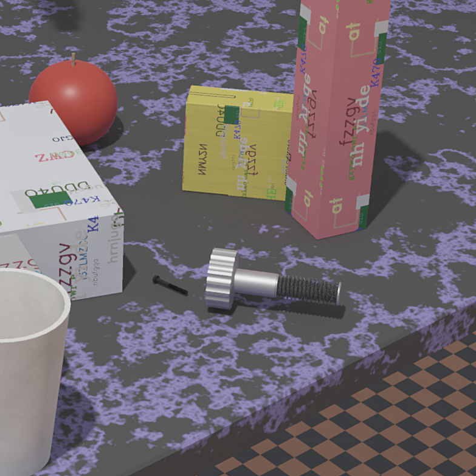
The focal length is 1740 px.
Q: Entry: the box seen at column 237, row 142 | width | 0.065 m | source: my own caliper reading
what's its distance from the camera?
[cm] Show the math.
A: Physical span ≈ 6.5 cm (given)
Edge pixels: (184, 138), (289, 147)
Span in pixels = √((289 - 184)² + (147 - 138)²) = 105 px
Distance = focal length × physical span / span in pixels = 1740 × 6.5 / 105 = 107.7 cm
